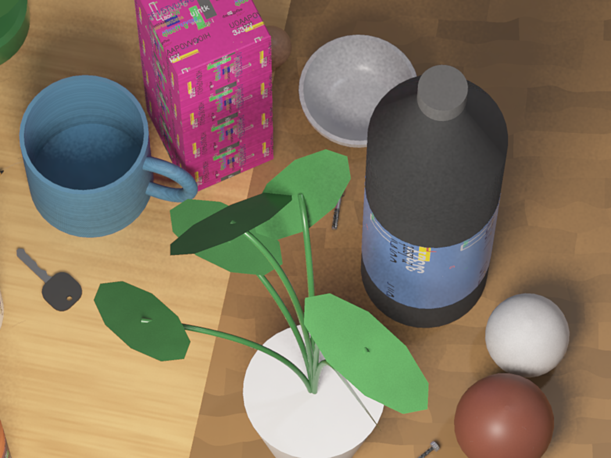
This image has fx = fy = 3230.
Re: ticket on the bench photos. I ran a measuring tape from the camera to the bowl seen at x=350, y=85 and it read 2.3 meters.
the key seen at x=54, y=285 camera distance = 2.2 meters
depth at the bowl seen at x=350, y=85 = 2.3 meters
